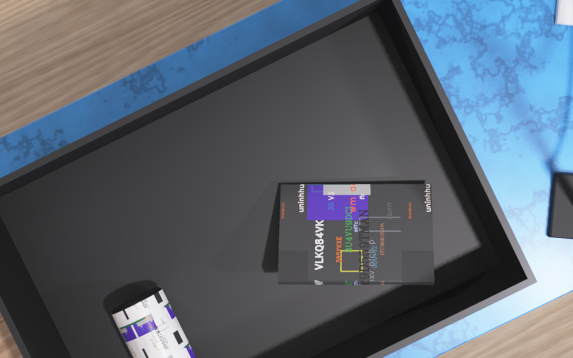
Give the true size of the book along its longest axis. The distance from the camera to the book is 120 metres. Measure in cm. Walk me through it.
120 metres can't be right, so I'll go by the picture.
Distance from the camera ≈ 145.4 cm
Opposite edges: (279, 234), (432, 234)
Apparent size = 432 - 279 = 153 px
Focal length ≈ 1110 px
Physical size = distance from the camera · apparent size / focal length = 145.4 · 153 / 1110 = 20.0 cm
